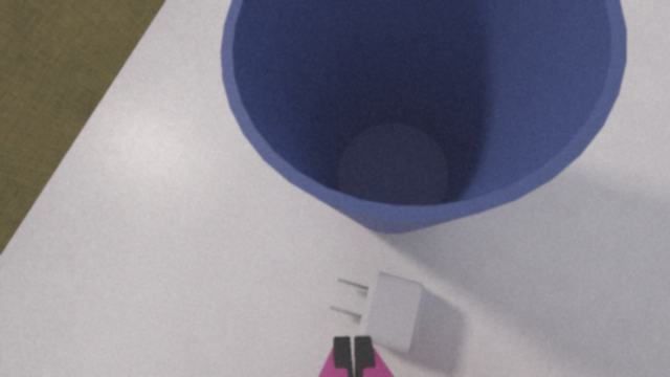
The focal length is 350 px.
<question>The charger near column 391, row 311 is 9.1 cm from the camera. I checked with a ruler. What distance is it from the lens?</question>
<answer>9.1 cm</answer>
